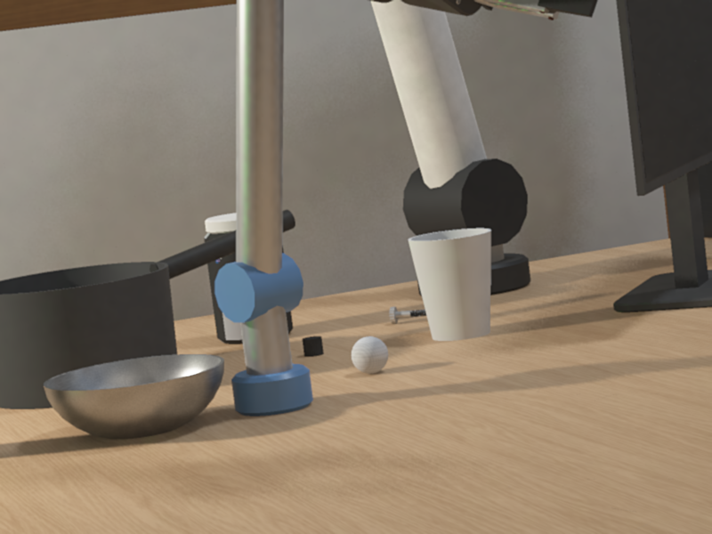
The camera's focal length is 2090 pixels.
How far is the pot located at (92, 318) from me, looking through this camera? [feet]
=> The depth is 6.7 ft.
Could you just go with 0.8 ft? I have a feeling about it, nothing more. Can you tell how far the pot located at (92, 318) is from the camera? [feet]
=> 6.7 ft, roughly.
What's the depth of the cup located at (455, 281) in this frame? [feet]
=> Depth: 7 ft.
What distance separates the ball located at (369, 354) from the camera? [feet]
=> 6.5 ft from the camera.
